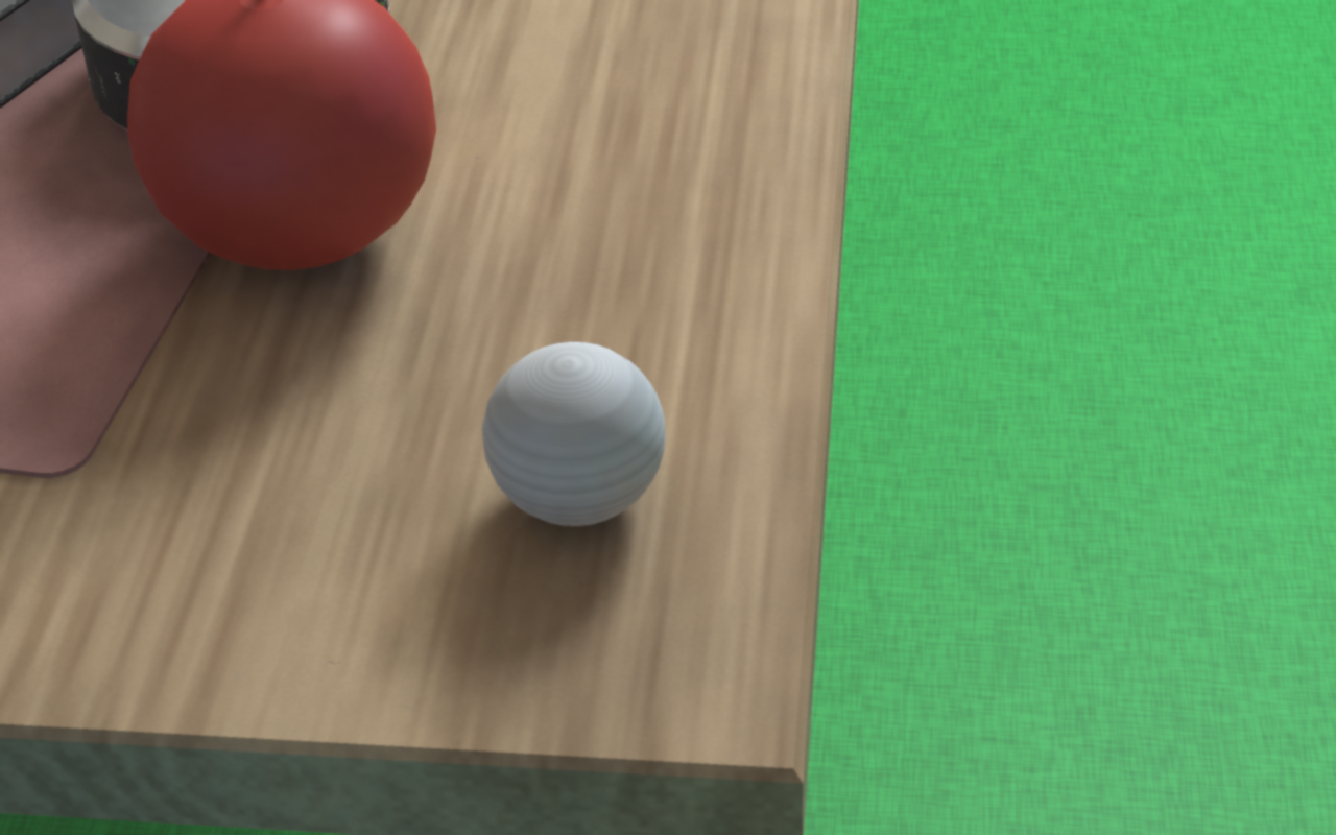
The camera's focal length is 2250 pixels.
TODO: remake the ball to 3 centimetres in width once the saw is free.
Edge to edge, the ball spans 4 centimetres.
